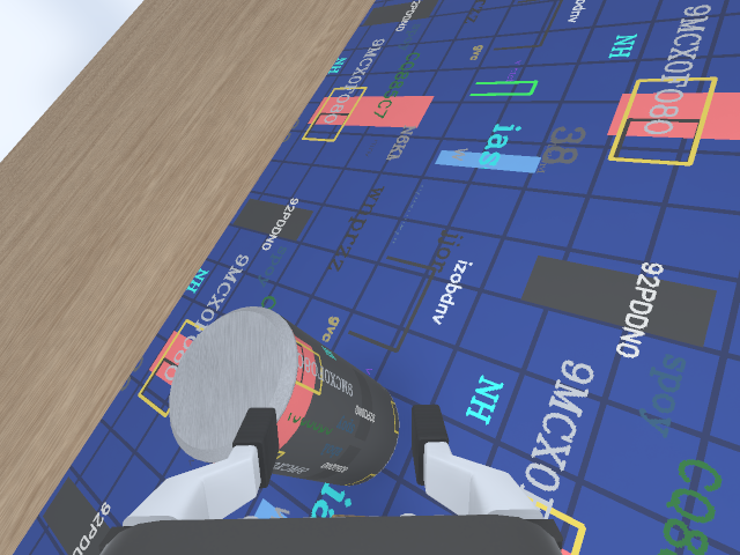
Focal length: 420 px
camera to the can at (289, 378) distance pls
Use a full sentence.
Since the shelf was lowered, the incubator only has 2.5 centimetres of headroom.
The camera is separated from the can at (289, 378) by 16 centimetres.

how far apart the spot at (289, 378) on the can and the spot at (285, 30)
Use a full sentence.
In the real scene, the spot at (289, 378) on the can and the spot at (285, 30) are separated by 272 centimetres, point to point.

